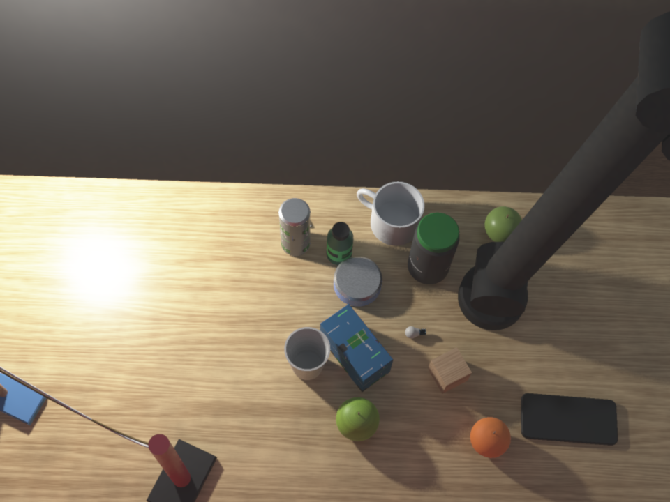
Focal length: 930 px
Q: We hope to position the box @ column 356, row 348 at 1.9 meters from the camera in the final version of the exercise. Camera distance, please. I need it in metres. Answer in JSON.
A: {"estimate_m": 1.54}
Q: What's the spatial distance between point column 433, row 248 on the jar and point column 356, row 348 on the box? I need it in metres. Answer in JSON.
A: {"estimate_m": 0.21}
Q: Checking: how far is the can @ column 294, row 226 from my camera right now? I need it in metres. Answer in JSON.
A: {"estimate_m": 1.57}
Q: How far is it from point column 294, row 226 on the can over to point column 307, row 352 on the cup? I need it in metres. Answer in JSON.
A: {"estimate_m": 0.22}
